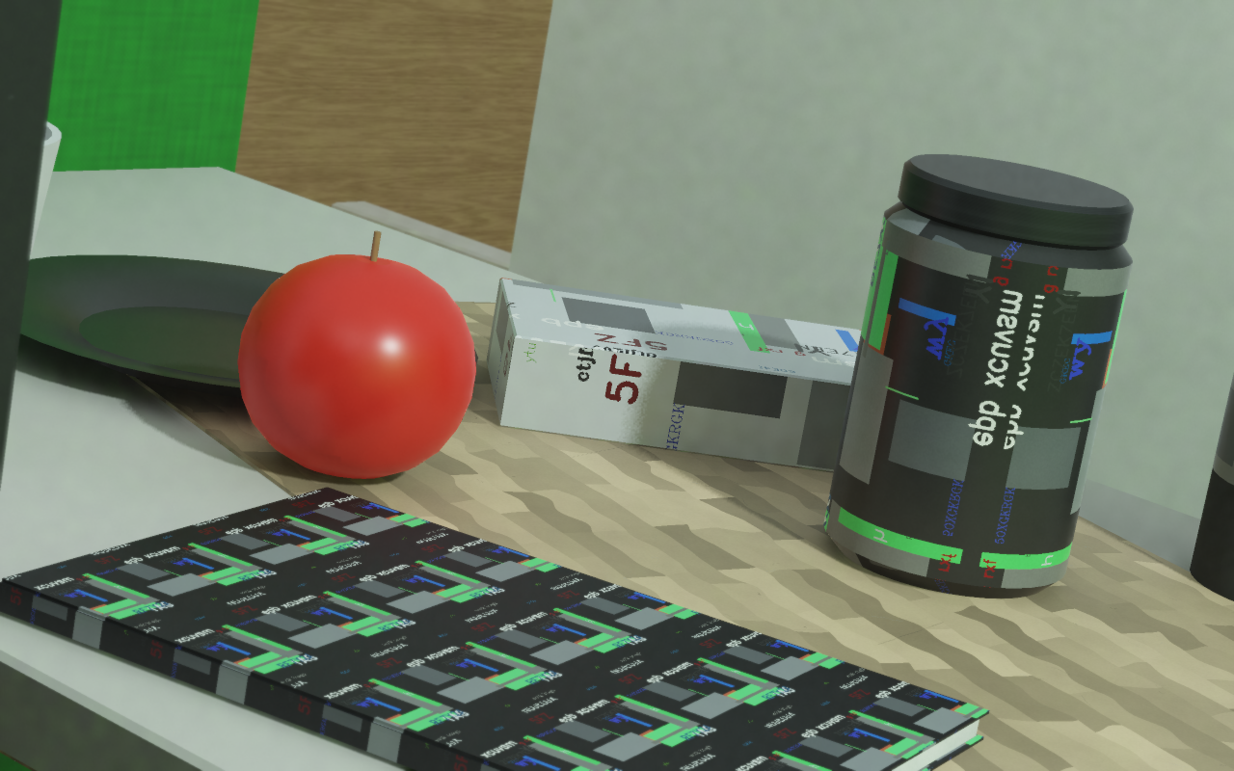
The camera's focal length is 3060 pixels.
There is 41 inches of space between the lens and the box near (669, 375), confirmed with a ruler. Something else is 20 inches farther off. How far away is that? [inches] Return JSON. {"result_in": 61}
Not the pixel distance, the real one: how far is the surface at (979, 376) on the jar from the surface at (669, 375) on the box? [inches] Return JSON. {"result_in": 6}
